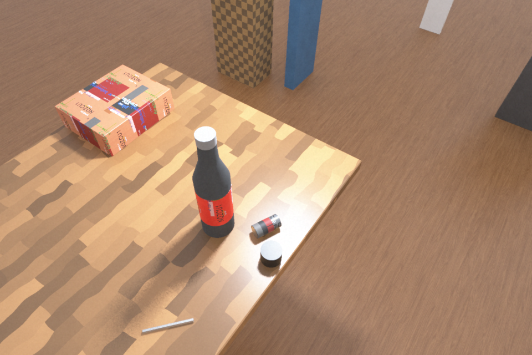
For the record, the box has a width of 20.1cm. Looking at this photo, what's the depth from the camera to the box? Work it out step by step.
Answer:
Physical size = 20.1 cm (your figure)
Opposite edges: (78, 135), (151, 79)
Size in pixels = sqrt((151 - 78)**2 + (135 - 79)**2) = 92 px
Focal length ~ 380 px
Distance from the camera = focal length * physical size / size in pixels = 380 * 20.1 / 92 = 83.0 cm
